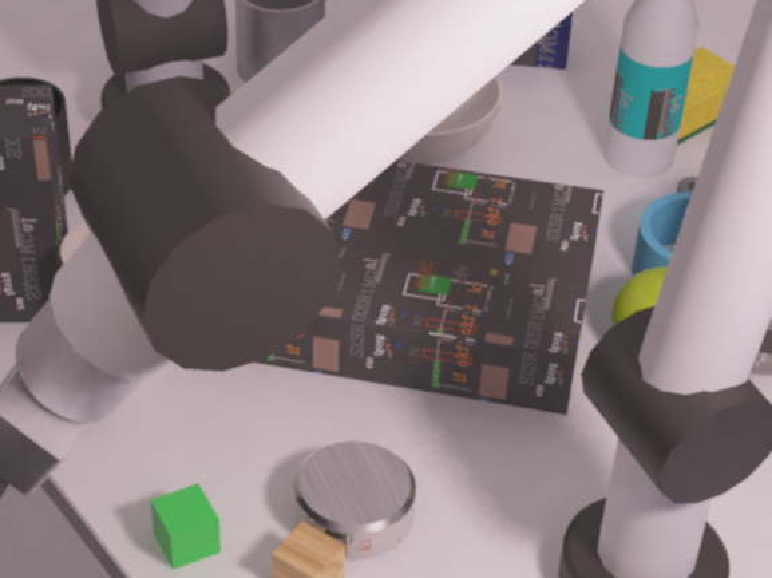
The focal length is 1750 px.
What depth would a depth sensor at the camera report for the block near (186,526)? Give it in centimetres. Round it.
approx. 118 centimeters
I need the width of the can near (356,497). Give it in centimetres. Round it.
approx. 8 centimeters
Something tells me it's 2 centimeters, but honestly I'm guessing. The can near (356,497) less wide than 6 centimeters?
no
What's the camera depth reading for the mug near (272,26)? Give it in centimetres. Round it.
approx. 155 centimeters
